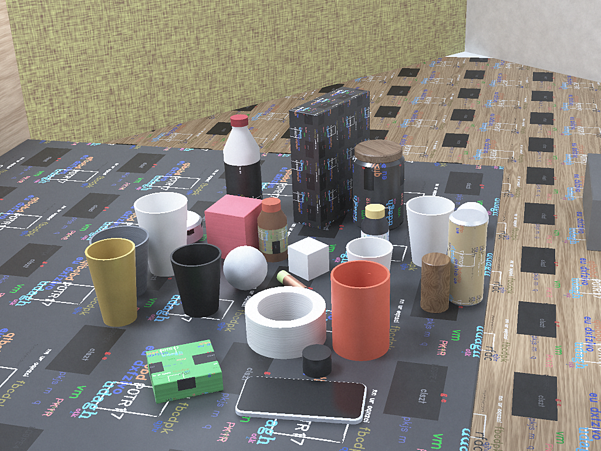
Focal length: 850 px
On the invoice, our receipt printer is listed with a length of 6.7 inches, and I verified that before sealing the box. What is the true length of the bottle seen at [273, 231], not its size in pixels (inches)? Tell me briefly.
Somewhere around 4.1 inches.

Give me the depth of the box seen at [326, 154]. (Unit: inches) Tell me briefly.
About 56.4 inches from the camera.

